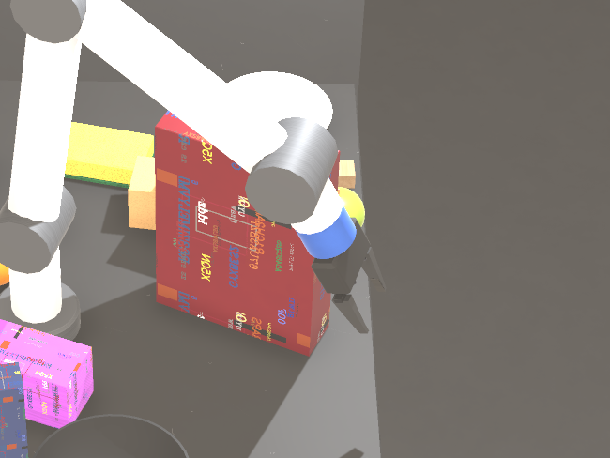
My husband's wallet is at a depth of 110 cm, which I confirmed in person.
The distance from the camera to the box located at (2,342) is 266 cm.
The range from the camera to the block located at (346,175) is 298 cm.
